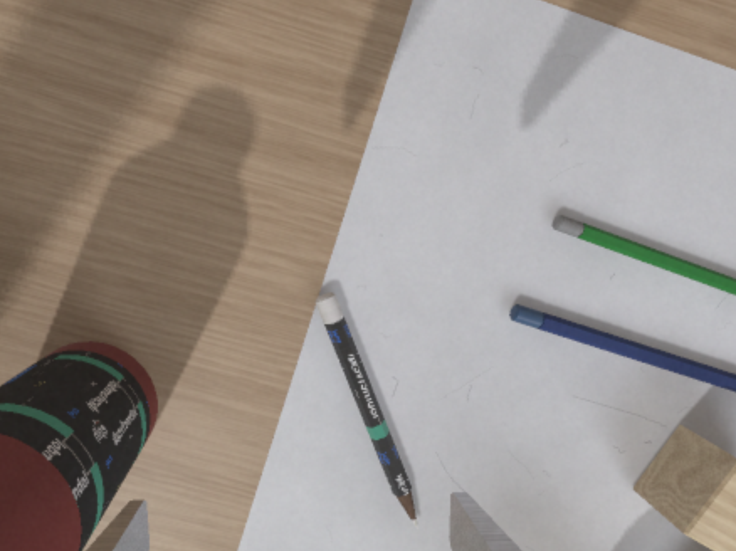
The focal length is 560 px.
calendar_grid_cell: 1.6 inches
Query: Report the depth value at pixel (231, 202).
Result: About 9.7 inches.
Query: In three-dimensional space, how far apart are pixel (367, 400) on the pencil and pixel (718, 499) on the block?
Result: About 6.1 inches.
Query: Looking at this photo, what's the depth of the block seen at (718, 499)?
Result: About 10 inches.
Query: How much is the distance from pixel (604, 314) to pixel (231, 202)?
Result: About 7.2 inches.
